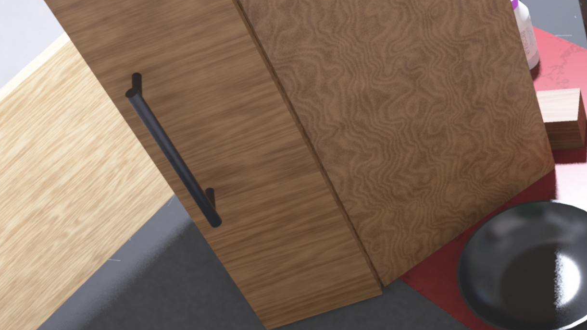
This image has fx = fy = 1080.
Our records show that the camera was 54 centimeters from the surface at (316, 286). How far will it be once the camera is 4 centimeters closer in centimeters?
50 centimeters

